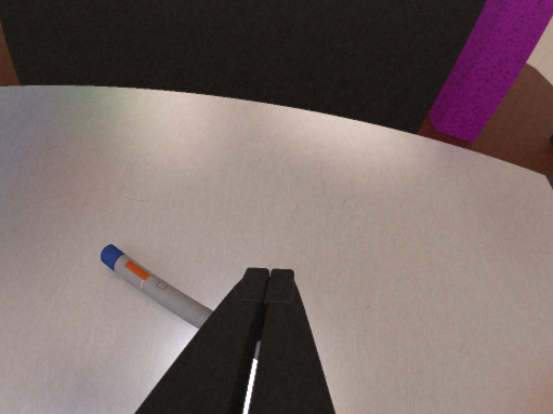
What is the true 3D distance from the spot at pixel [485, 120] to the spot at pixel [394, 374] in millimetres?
~1572 millimeters
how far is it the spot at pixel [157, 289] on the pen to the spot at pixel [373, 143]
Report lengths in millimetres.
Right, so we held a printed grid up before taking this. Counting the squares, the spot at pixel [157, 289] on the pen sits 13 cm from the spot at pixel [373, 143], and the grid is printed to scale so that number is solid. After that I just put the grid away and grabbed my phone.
It comes to 130 millimeters.
